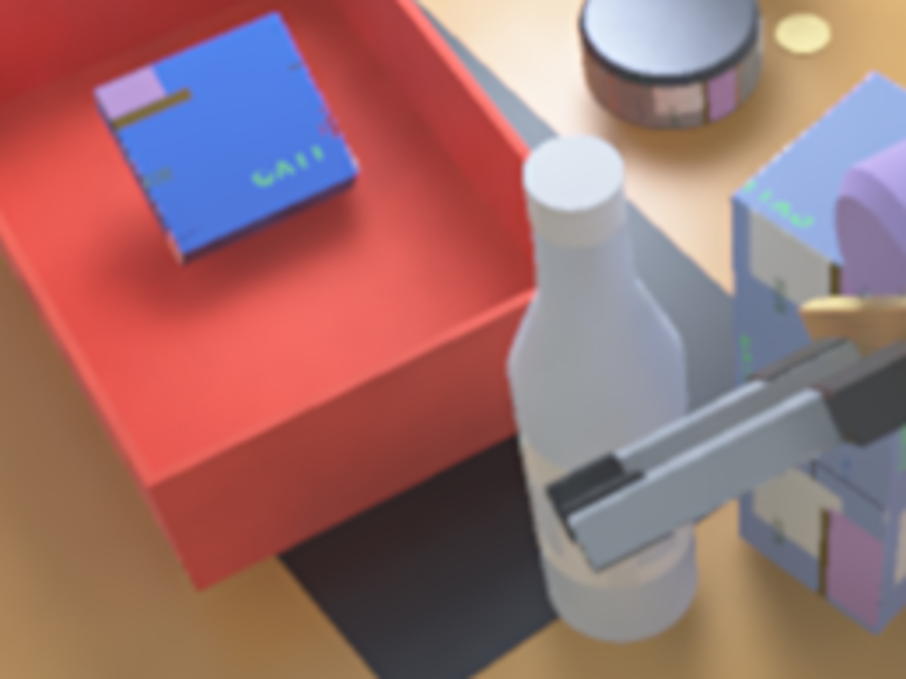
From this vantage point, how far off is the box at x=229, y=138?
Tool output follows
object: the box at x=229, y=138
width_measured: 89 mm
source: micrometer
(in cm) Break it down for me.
Real span ≈ 8.9 cm (given)
Endpoints: (137, 182), (316, 92)
Span in pixels = √((316 - 137)² + (182 - 92)²) = 200 px
Focal length ≈ 1990 px
Depth = focal length × real span / span in pixels = 1990 × 8.9 / 200 = 88.6 cm
